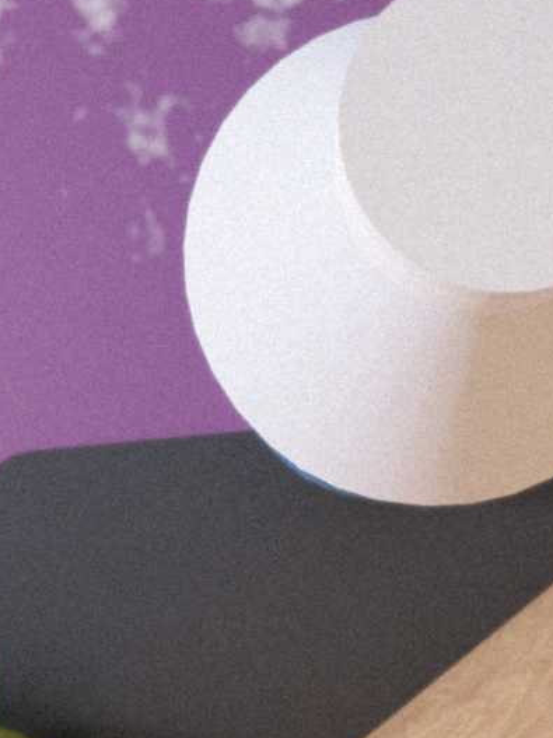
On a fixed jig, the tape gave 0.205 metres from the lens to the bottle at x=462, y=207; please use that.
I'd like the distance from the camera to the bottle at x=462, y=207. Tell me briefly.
The camera is 0.205 metres from the bottle at x=462, y=207.
